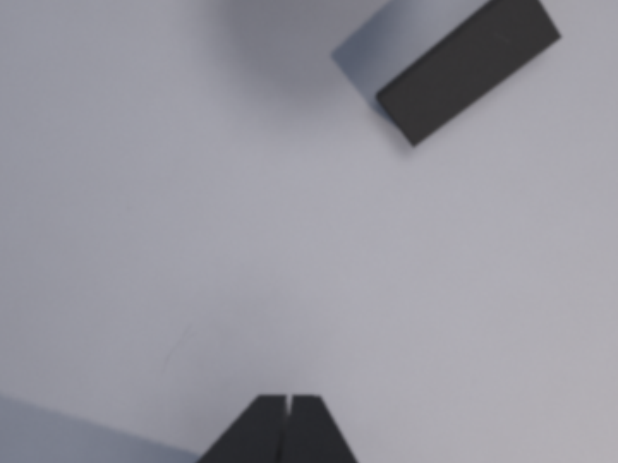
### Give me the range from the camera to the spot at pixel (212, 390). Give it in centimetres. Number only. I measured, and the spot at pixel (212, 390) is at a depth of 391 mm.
39.1

